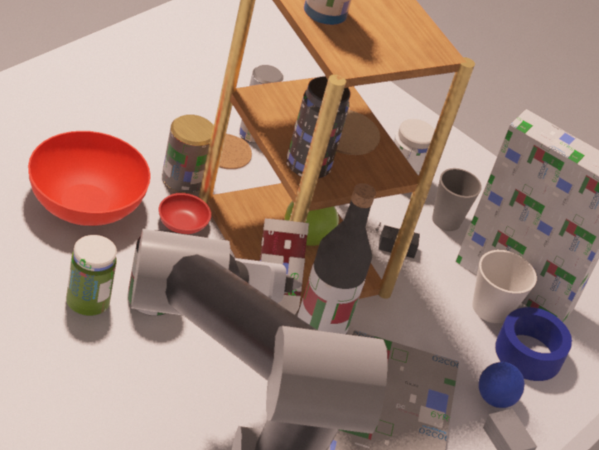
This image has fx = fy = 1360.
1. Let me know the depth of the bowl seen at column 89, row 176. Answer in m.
2.15 m
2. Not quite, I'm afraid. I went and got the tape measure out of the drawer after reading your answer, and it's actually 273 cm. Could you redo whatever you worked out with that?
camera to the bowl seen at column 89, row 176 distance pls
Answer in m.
2.73 m
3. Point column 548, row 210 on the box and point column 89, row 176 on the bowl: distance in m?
0.91 m
